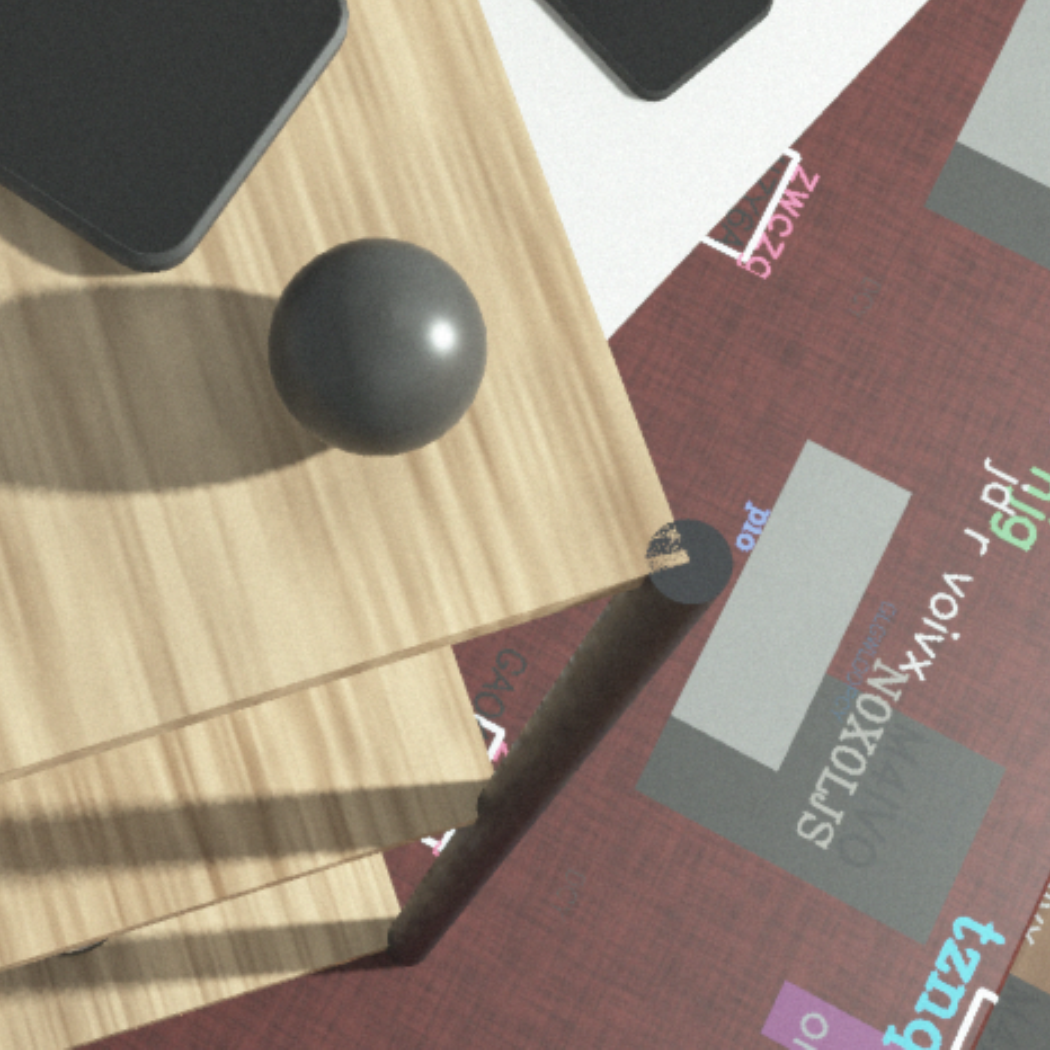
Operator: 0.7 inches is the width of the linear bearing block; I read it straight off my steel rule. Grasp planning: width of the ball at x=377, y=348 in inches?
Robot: 1.6 inches
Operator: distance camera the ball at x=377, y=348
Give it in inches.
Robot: 24.7 inches
